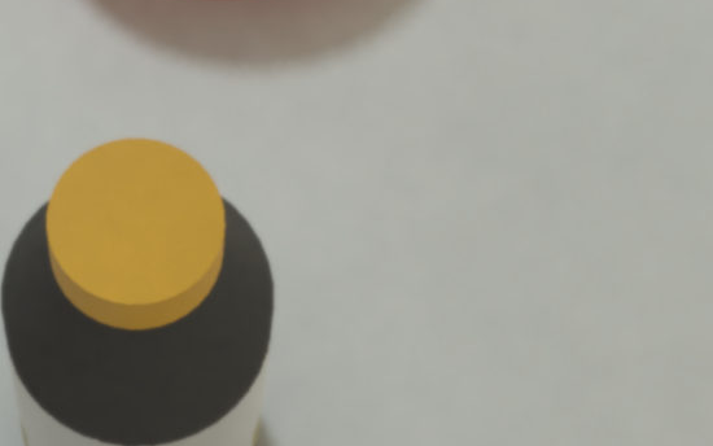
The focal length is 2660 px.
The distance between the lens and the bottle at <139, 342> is 18.1 in.
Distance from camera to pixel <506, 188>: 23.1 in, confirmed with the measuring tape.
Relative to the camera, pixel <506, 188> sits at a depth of 23.1 in.
